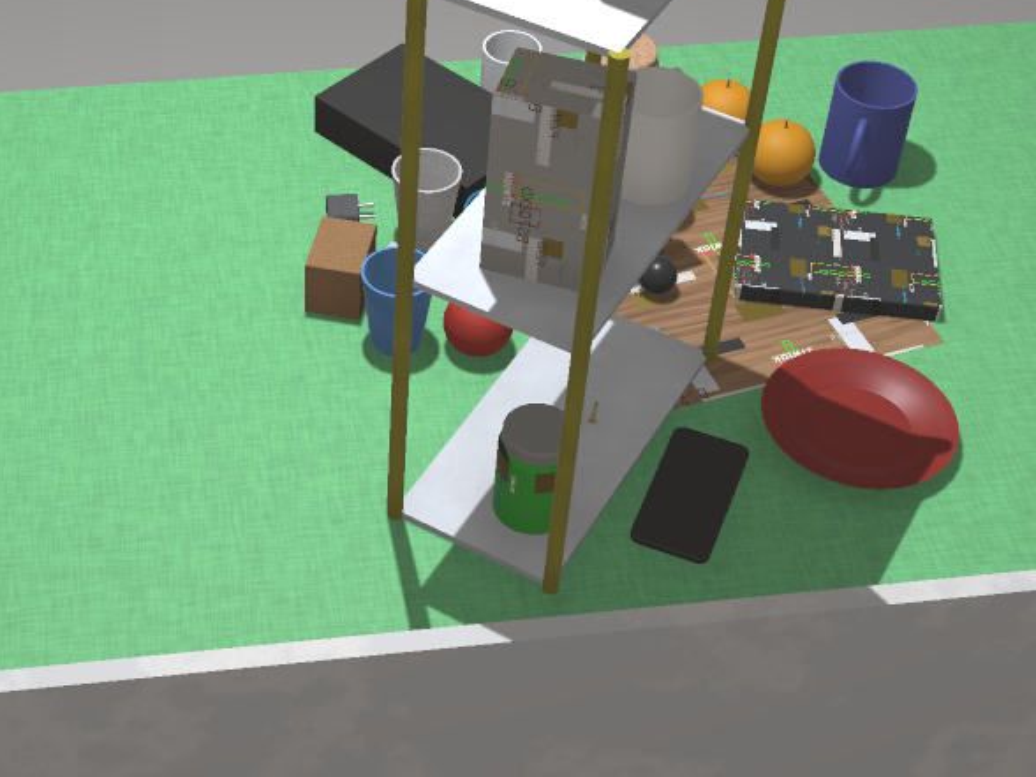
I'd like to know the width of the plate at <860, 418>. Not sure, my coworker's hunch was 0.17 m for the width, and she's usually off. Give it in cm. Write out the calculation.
Distance from the camera ≈ 182.9 cm
Edge pixels: (764, 386), (955, 450)
Span in pixels = √((955 - 764)² + (450 - 386)²) = 201 px
Focal length ≈ 1950 px
Real span = distance from the camera · span in pixels / focal length = 182.9 · 201 / 1950 = 18.9 cm
